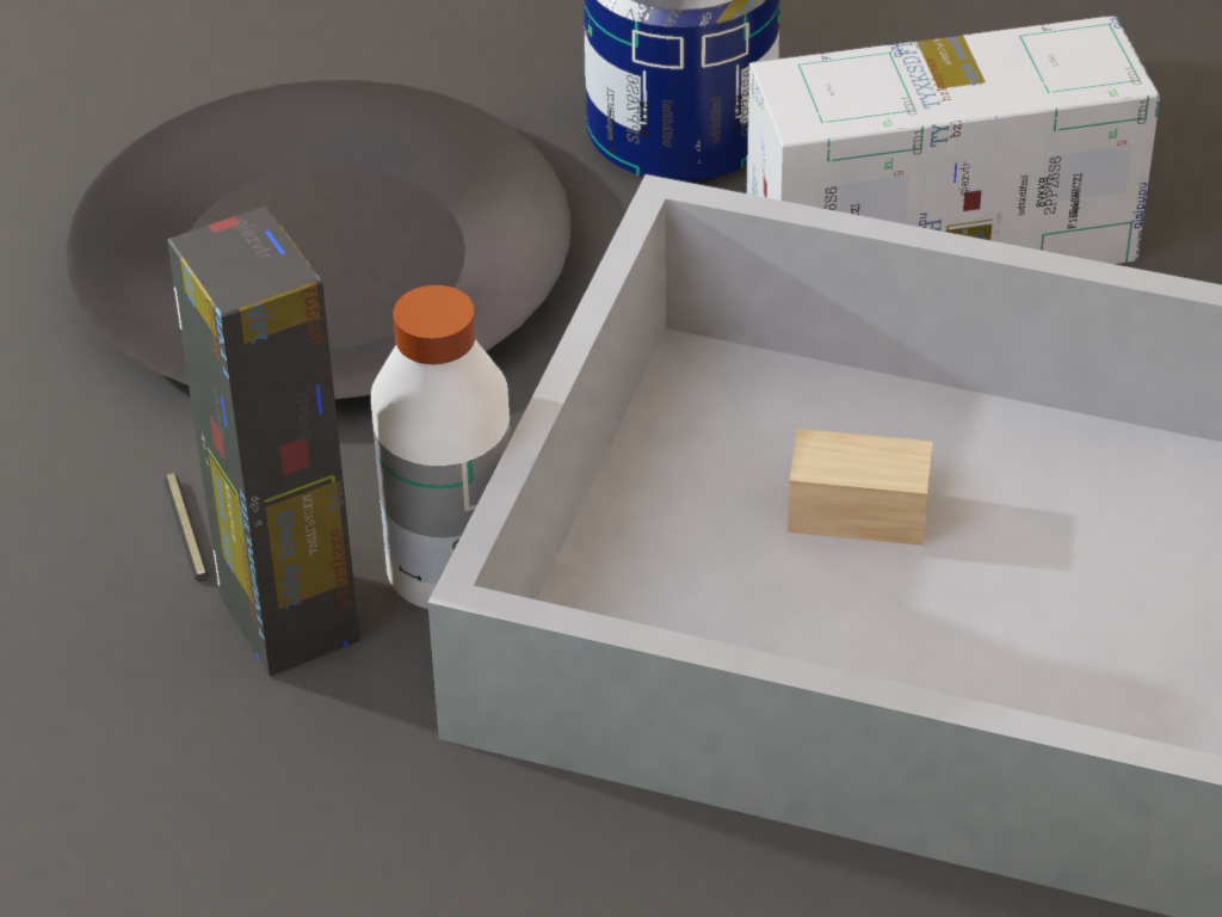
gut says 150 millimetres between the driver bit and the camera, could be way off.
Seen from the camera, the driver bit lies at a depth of 1229 millimetres.
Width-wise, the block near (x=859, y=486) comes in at 54 millimetres.
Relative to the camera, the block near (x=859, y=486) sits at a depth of 1203 millimetres.
